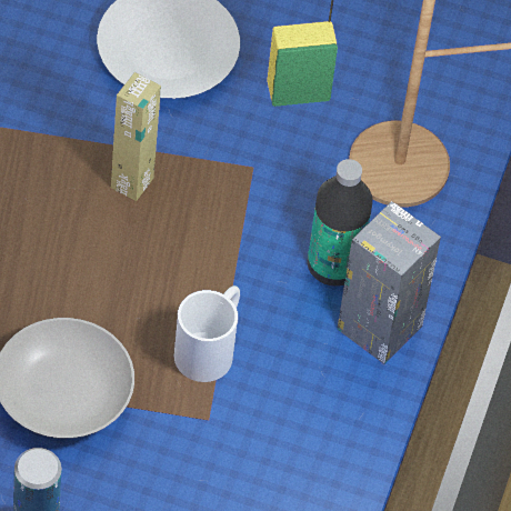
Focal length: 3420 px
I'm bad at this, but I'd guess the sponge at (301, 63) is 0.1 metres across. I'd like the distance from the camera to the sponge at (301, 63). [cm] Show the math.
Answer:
True size: about 7.7 cm
Edge pixels: (269, 66), (334, 60)
Apparent size = sqrt((334 - 269)^2 + (66 - 60)^2) = 65 px
Depth = focal length * true size / apparent size = 3420 * 7.7 / 65 = 405.1 cm
